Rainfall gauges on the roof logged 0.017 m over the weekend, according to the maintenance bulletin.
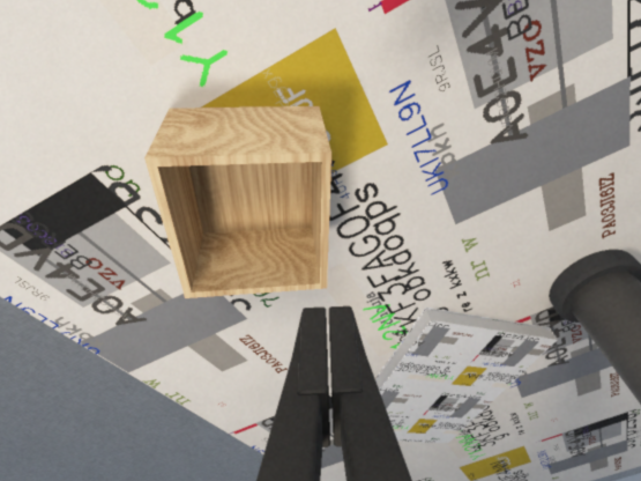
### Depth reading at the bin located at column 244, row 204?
about 0.307 m

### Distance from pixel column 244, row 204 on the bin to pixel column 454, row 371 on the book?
about 0.319 m

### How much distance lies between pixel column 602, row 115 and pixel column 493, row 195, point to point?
about 0.094 m

